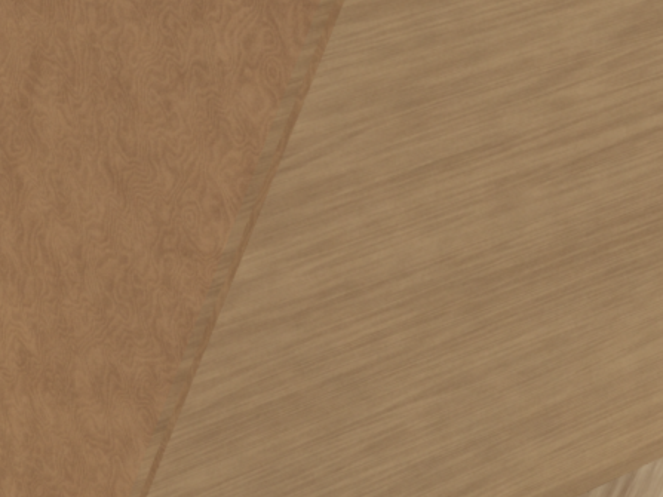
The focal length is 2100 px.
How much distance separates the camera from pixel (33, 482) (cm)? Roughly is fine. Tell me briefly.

Looks like 87 centimetres.

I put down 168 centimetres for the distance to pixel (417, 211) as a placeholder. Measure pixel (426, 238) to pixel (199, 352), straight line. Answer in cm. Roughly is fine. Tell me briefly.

It's about 9 centimetres.

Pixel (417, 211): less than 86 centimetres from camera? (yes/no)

Yes.

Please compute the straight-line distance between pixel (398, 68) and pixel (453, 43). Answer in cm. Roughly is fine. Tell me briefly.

Roughly 2 centimetres in a straight line.

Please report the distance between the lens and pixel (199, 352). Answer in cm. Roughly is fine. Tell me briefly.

Somewhere near 73 centimetres.

